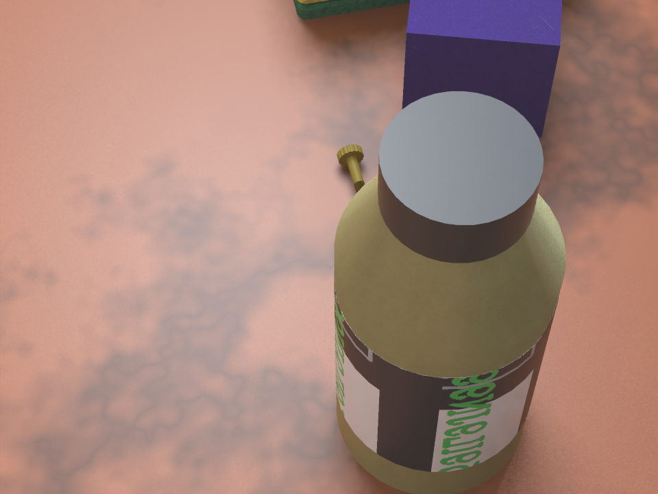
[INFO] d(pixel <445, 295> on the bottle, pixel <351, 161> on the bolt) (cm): 12
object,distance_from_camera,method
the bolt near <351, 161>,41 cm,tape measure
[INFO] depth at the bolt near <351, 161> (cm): 41
